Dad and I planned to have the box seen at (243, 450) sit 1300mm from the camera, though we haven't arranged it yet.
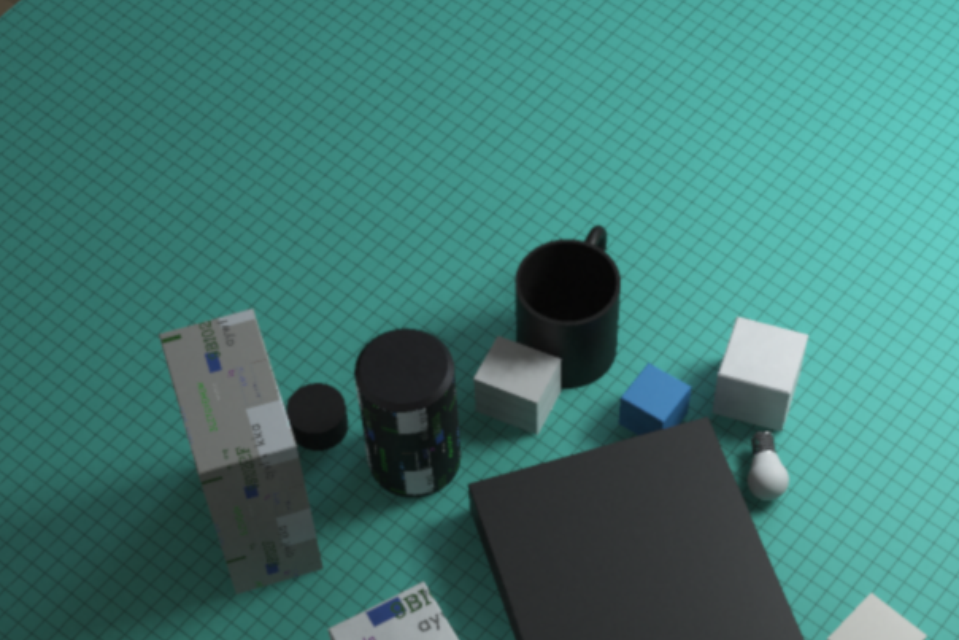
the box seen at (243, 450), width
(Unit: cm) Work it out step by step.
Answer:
Distance ~ 115.9 cm
Edges: (195, 464), (293, 436)
Apparent size = sqrt((293 - 195)**2 + (464 - 436)**2) = 102 px
Focal length ~ 1890 px
Real size = distance * apparent size / focal length = 115.9 * 102 / 1890 = 6.3 cm
